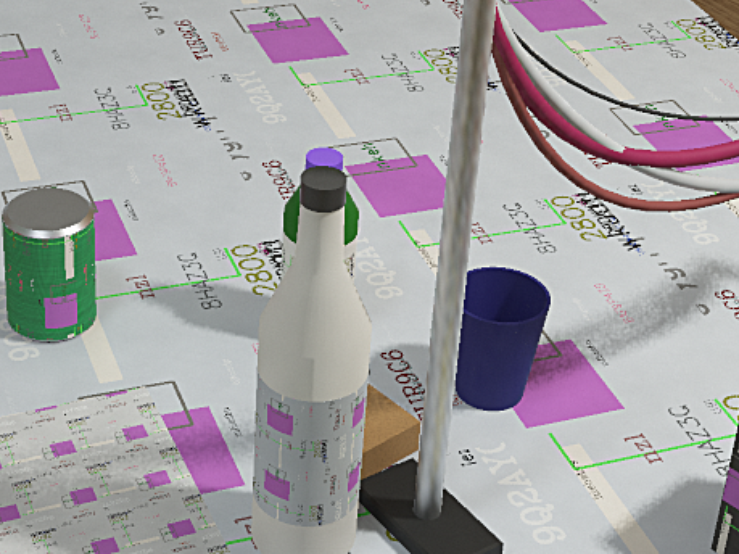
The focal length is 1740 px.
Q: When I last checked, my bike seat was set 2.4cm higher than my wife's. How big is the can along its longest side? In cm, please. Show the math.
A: Distance: about 143.2 cm
Edges: (47, 188), (51, 341)
Size in the image = sqrt((51 - 47)^2 + (341 - 188)^2) = 153 px
True size = distance * size in the image / focal length = 143.2 * 153 / 1740 = 12.6 cm
